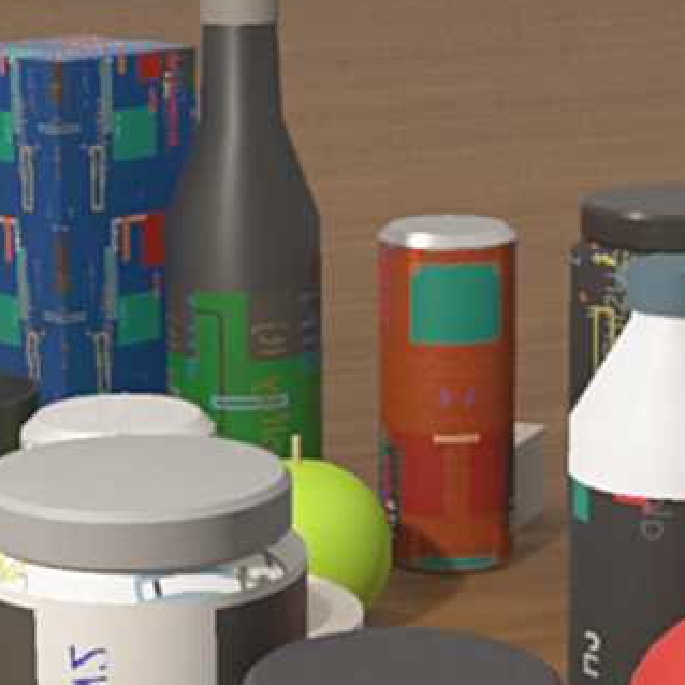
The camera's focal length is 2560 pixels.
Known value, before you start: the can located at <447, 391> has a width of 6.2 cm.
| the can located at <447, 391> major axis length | 16.7 cm |
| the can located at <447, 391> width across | 6.2 cm |
